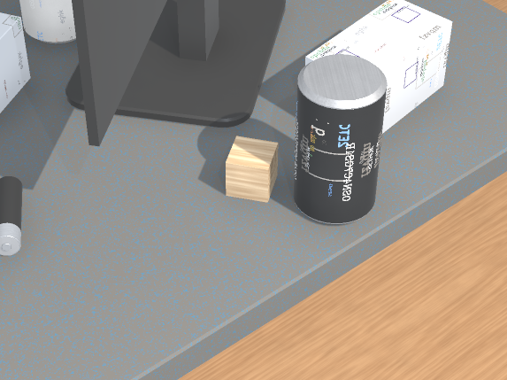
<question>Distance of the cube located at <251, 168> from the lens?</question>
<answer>0.899 m</answer>
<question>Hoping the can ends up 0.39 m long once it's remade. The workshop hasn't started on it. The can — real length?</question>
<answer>0.133 m</answer>
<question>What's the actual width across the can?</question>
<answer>0.065 m</answer>
